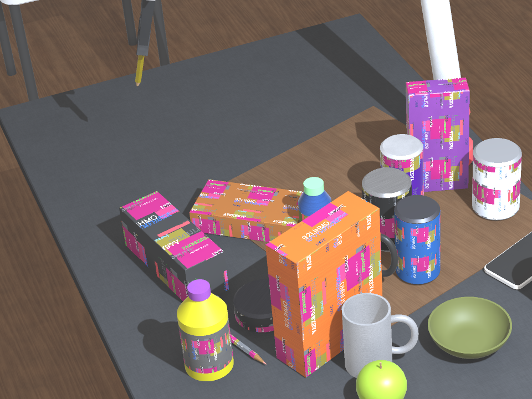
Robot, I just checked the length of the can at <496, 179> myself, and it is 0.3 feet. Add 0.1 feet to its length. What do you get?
0.4 feet.
